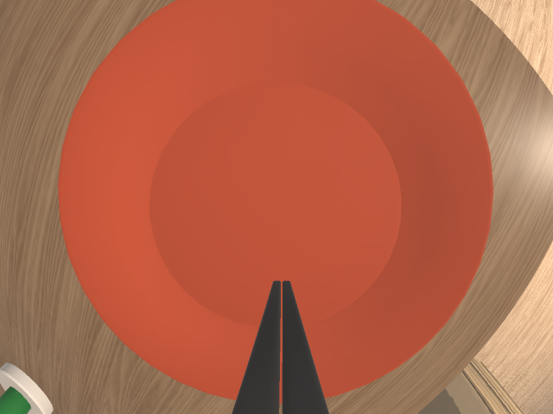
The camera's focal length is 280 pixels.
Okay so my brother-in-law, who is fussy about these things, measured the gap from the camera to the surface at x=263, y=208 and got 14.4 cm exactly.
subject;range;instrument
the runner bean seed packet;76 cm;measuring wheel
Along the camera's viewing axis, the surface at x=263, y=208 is 14.4 cm out.
